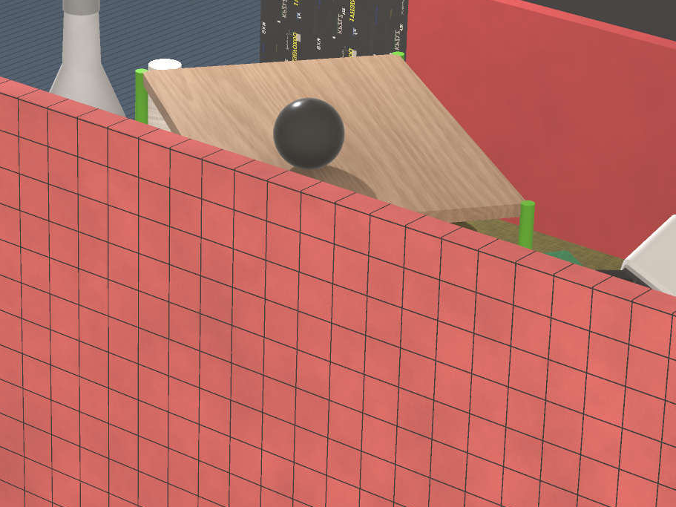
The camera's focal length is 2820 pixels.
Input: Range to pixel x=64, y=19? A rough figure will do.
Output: 229 cm
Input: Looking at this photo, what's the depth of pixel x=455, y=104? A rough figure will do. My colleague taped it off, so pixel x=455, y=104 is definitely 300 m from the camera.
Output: About 295 cm, going by the photo. Is 300 m a typo?
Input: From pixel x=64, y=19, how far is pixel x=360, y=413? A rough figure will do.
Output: 68 cm
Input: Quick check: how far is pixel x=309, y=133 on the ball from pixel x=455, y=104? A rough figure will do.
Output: 77 cm
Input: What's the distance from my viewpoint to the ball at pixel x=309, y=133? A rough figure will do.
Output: 220 cm
